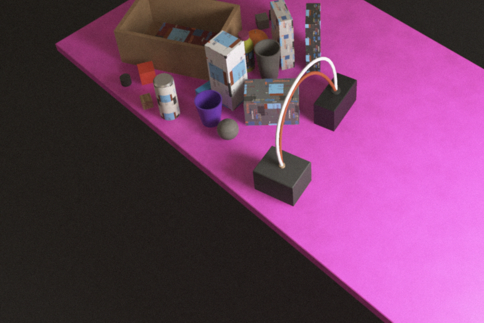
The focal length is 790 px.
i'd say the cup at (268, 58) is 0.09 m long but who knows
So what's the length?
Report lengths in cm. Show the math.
Distance: about 217.4 cm
Edges: (267, 39), (267, 78)
Size in the image = 78 - 39 = 39 px
True size = distance * size in the image / focal length = 217.4 * 39 / 790 = 10.7 cm
